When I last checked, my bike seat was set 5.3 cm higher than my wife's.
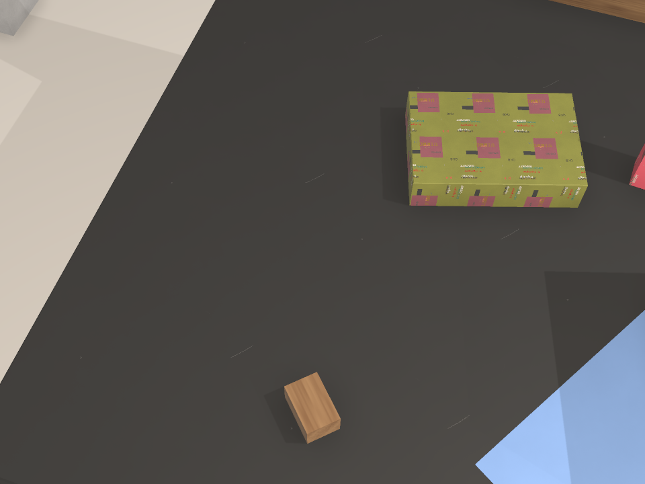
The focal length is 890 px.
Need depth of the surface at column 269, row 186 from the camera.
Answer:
107.9 cm
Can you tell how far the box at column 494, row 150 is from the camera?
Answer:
104.9 cm
